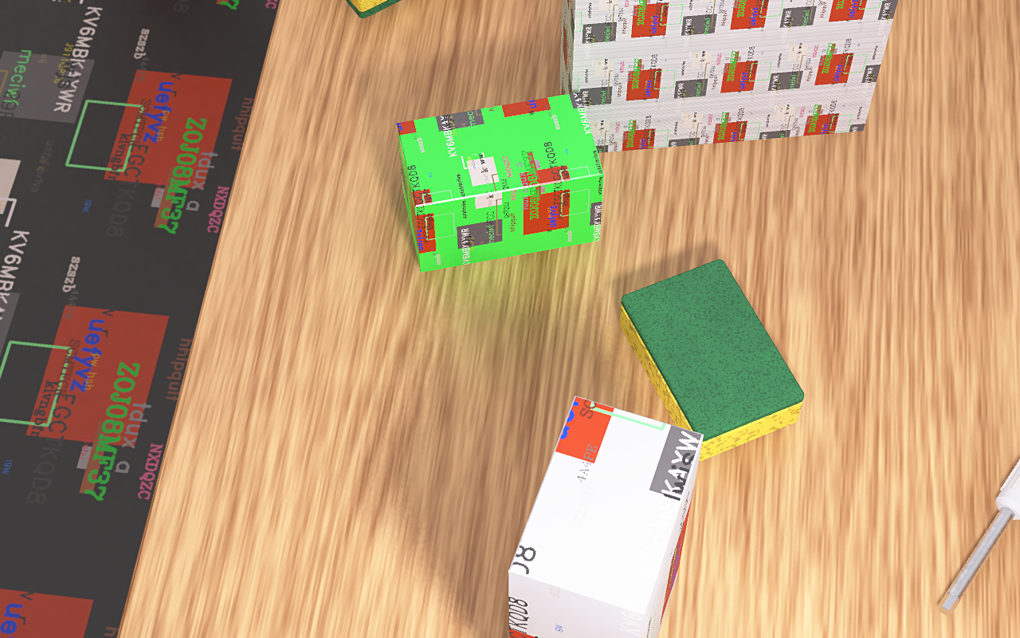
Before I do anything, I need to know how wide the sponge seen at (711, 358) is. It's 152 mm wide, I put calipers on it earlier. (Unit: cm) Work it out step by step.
Actual size: about 15.2 cm, as given
No estimate is needed, so the answer is 15.2 cm.
